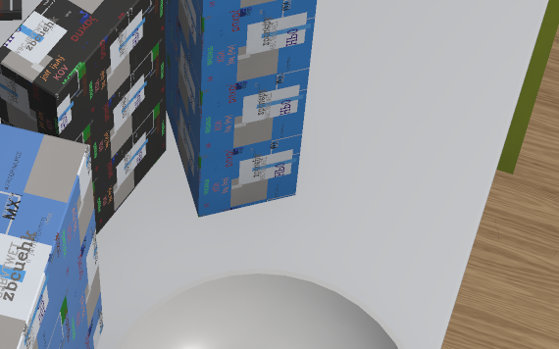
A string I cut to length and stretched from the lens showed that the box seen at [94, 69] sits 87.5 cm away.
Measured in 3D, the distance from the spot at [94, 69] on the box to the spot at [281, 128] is 11.8 cm.
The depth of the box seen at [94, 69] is 87.5 cm.
